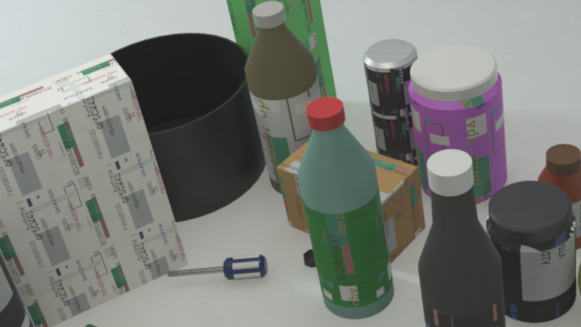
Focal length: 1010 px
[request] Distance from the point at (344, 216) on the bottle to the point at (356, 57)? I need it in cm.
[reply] 46.4cm.
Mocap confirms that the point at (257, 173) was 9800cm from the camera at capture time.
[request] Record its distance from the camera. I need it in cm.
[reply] About 109.2cm, going by the photo. Is 9800cm a typo?
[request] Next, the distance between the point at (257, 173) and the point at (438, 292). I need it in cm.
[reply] 40.1cm.
